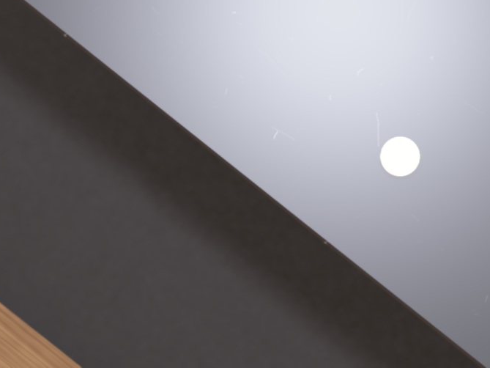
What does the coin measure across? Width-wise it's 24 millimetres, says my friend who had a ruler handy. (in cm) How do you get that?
Physical size = 2.4 cm (as stated)
So the width is 2.4 cm.
